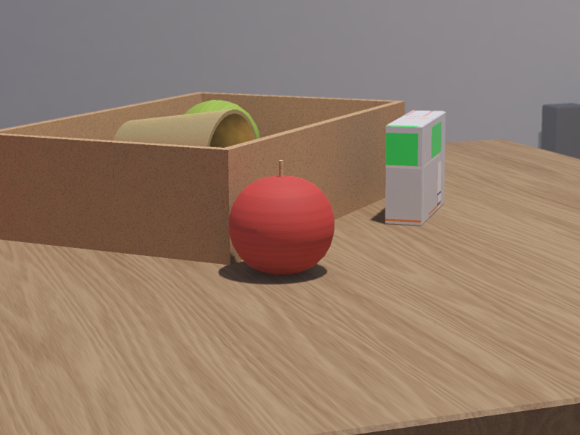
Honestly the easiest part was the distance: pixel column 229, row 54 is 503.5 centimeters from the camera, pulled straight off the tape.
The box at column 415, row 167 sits 104.1 centimeters from the camera.
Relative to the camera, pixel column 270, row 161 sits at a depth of 96.5 centimeters.
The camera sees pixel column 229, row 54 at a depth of 503.5 centimeters.
